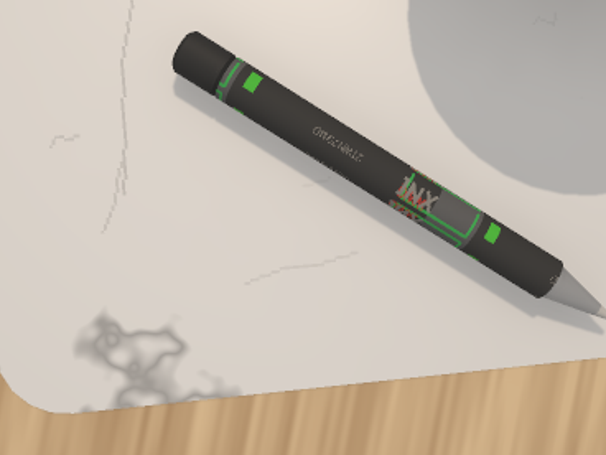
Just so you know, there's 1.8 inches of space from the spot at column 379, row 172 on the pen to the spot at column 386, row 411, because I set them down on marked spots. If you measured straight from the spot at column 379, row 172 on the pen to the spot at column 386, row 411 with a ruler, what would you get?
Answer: 1.8 inches.
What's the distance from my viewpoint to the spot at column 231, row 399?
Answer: Roughly 5.2 inches.
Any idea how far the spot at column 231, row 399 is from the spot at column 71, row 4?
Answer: Roughly 3.1 inches.
